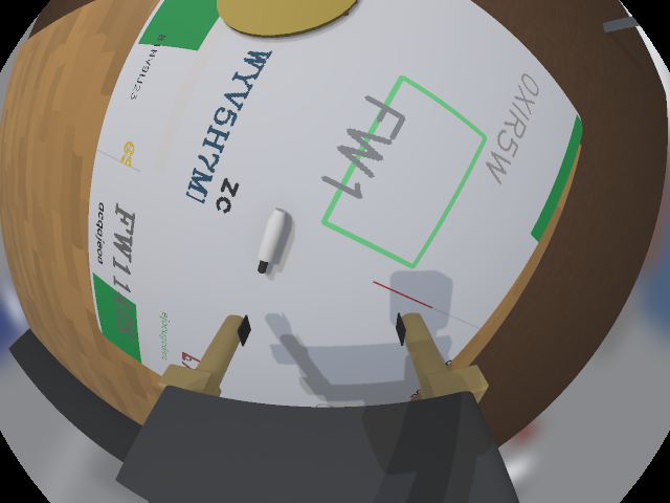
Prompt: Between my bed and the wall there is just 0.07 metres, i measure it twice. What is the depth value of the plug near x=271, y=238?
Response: 0.13 metres.

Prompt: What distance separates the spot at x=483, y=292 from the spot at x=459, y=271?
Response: 0.04 metres.

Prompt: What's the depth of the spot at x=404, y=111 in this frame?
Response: 0.12 metres.

